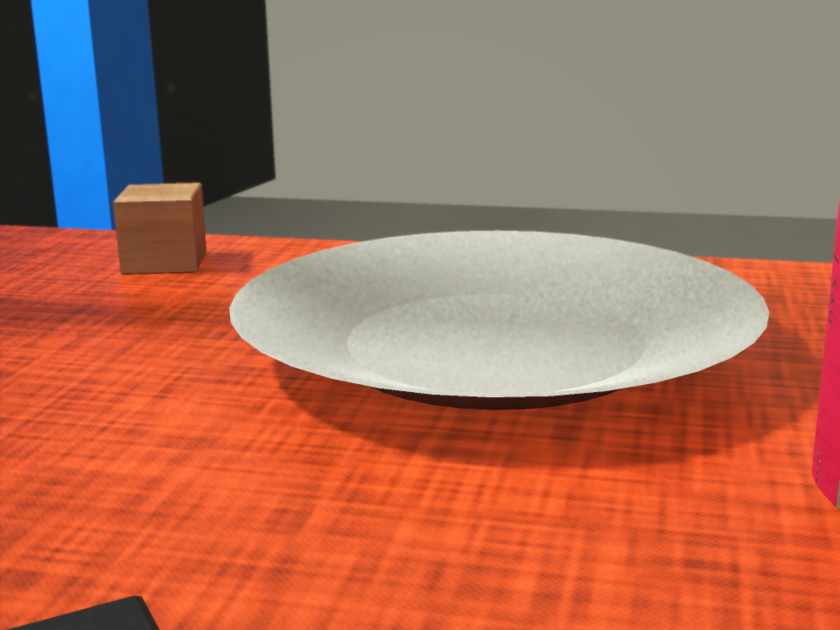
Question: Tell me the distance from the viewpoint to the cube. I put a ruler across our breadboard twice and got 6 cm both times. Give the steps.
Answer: Actual size ≈ 4.0 cm
Edge pixels: (116, 230), (204, 227)
Size in the image = √((204 - 116)² + (230 - 227)²) = 88 px
Focal length ≈ 1140 px
Distance = focal length · actual size / size in the image = 1140 · 4.0 / 88 = 51.8 cm
